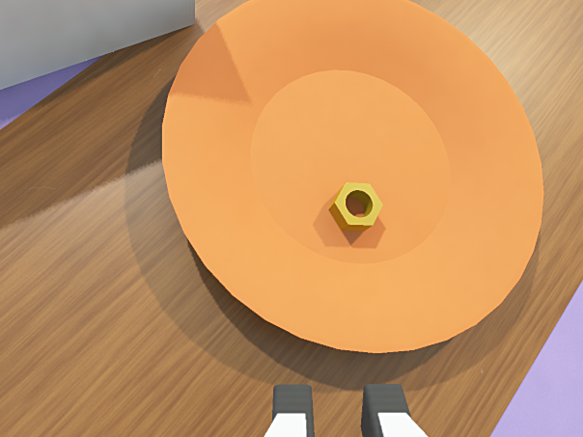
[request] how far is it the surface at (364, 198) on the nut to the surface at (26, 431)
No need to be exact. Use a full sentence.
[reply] Taking depth into account, the surface at (364, 198) on the nut and the surface at (26, 431) are 6 inches apart.
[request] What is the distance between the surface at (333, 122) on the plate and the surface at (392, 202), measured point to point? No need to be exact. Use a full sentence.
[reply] A straight line from the surface at (333, 122) on the plate to the surface at (392, 202) would be 2 inches long.
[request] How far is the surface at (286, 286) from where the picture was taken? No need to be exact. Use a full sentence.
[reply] In camera coordinates, the surface at (286, 286) has a depth of 7 inches.
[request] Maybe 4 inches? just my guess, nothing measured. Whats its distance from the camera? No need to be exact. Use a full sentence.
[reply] Along the camera's viewing axis, the surface at (286, 286) is 7 inches out.
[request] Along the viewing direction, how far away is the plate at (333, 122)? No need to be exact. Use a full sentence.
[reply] The camera sees the plate at (333, 122) at a depth of 9 inches.
